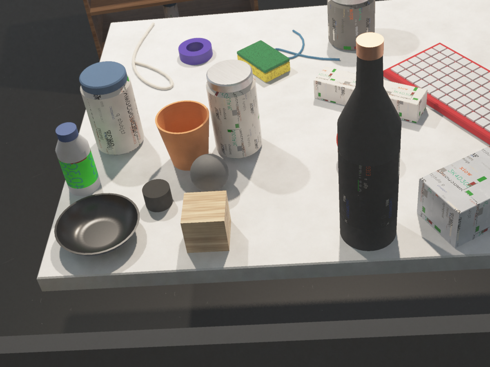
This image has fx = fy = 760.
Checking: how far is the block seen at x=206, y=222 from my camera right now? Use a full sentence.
The range from the camera to the block seen at x=206, y=222 is 0.989 metres.
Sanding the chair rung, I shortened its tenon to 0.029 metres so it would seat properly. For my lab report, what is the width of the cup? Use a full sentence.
Measured across, the cup comes to 0.073 metres.
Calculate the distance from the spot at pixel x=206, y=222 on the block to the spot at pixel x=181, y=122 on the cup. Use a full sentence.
The vector from the spot at pixel x=206, y=222 on the block to the spot at pixel x=181, y=122 on the cup has a length of 0.237 metres.
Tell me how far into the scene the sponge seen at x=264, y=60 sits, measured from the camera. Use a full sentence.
Measured from the camera, the sponge seen at x=264, y=60 is 1.31 metres away.
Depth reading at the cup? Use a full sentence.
Along the camera's viewing axis, the cup is 1.169 metres out.
